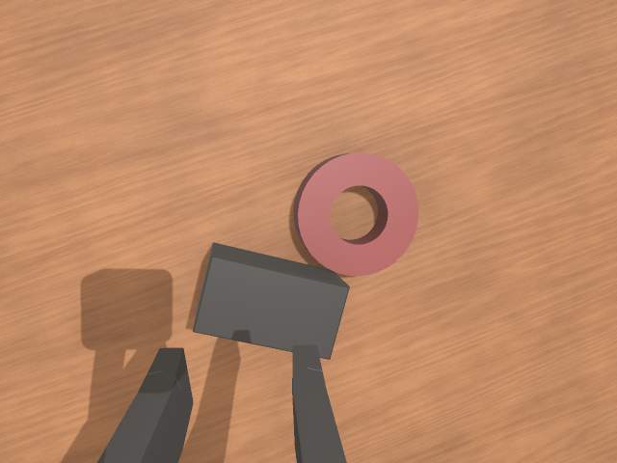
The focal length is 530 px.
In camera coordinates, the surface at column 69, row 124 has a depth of 27.2 cm.
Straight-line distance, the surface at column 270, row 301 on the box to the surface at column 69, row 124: 14 cm.
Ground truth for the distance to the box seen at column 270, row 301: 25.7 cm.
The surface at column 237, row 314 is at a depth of 25.5 cm.
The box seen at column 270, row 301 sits 25.7 cm from the camera.
